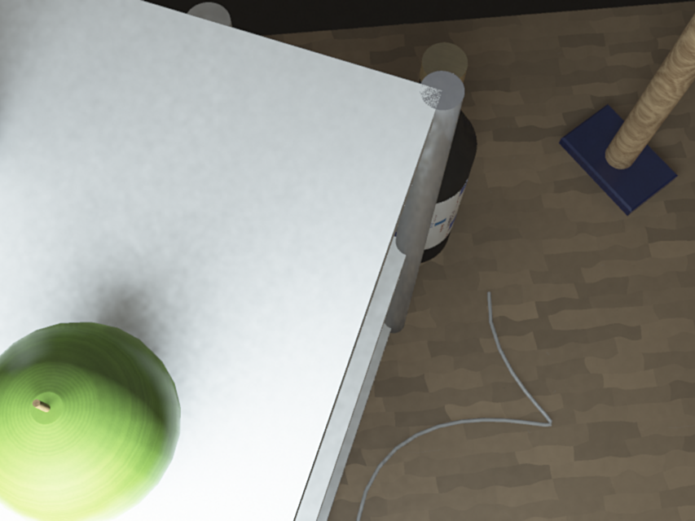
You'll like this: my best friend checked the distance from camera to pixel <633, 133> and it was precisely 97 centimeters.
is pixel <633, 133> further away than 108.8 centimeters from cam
No
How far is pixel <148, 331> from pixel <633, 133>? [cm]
70 centimeters
